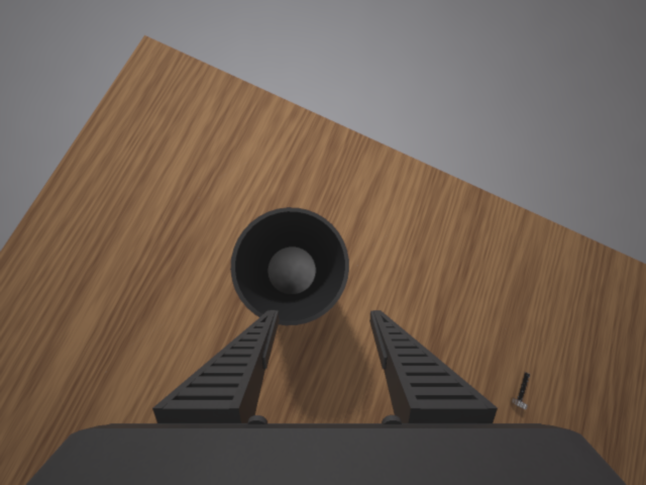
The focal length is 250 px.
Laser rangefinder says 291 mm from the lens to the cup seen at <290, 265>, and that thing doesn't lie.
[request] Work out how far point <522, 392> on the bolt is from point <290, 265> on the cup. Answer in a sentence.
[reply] The segment joining point <522, 392> on the bolt and point <290, 265> on the cup has a length of 309 mm.
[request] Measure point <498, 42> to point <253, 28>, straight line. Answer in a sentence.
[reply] In the real scene, point <498, 42> and point <253, 28> are separated by 1494 mm, point to point.
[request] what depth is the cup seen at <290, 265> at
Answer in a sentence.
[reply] The camera is separated from the cup seen at <290, 265> by 291 mm.
